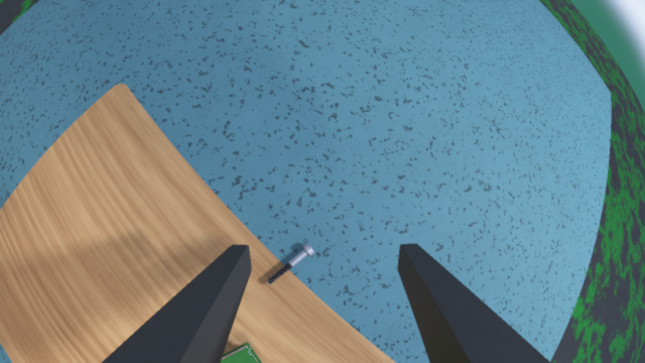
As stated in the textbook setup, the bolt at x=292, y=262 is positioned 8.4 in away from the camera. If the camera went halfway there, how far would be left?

That would be 4.2 in.

